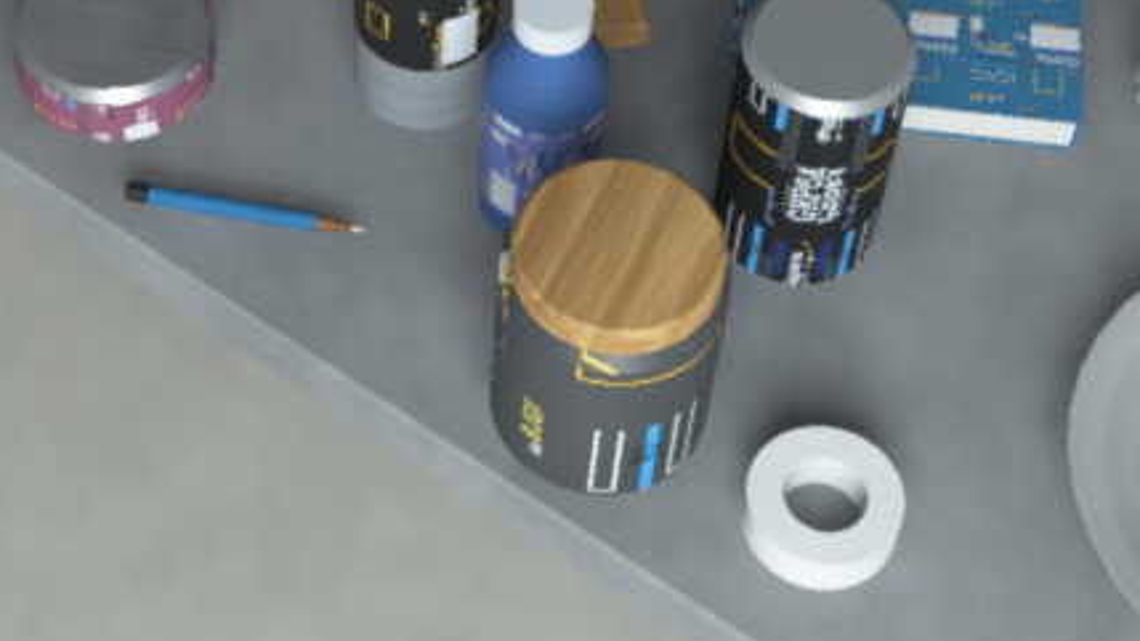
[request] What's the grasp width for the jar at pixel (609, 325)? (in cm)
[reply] 8.2
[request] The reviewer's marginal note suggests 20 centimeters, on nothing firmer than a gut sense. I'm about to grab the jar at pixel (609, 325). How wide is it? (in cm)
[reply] 8.2
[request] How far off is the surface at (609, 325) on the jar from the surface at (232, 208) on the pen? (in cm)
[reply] 21.5
